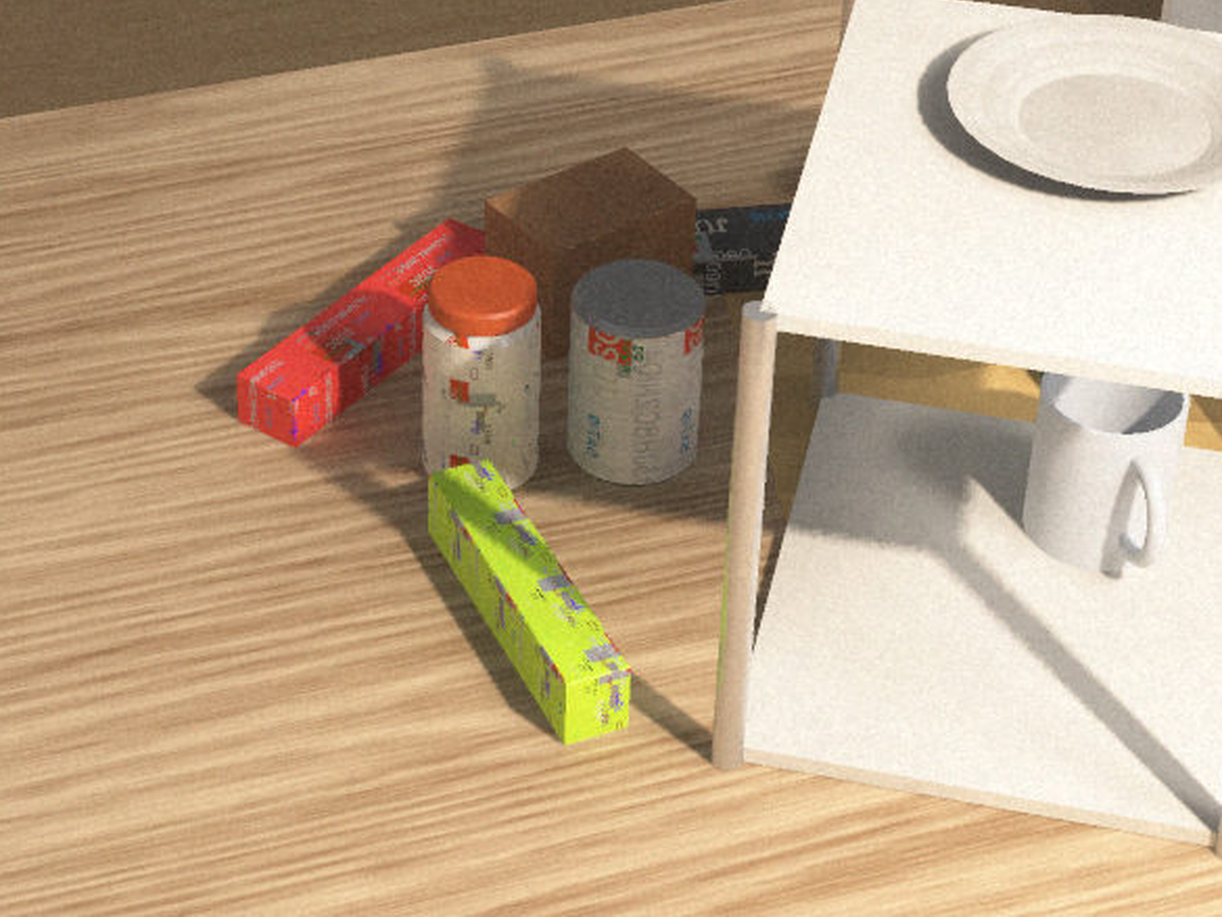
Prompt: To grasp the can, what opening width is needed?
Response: 0.07m

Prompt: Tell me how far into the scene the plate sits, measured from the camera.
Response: 1.57m

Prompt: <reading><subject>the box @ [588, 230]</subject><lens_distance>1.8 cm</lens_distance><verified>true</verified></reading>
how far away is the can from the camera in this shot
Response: 1.72m

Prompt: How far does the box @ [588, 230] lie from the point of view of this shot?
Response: That 1.8 cm doesn't fit this picture. I'd estimate 1.84m.

